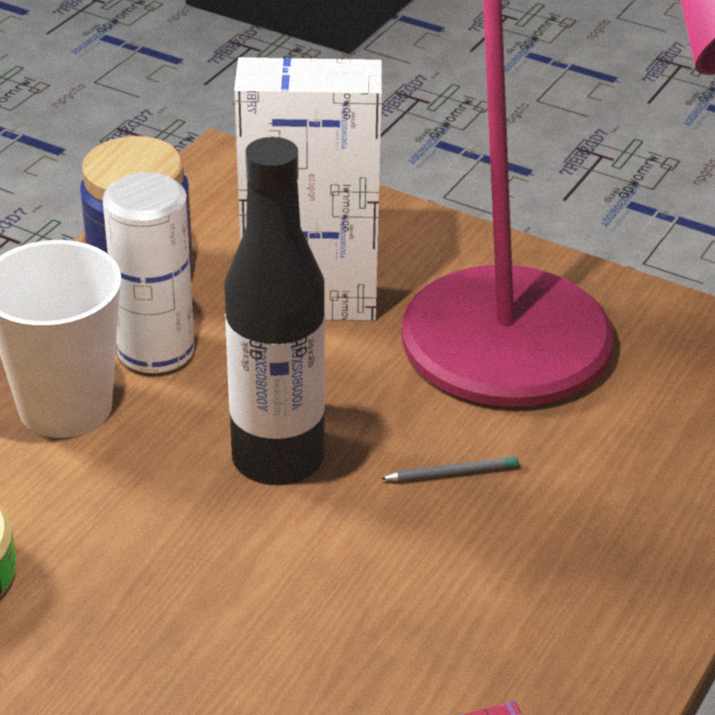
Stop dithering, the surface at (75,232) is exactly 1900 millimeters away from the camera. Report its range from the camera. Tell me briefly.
The depth is 1900 millimeters.
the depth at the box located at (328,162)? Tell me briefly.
It's 871 millimeters away.
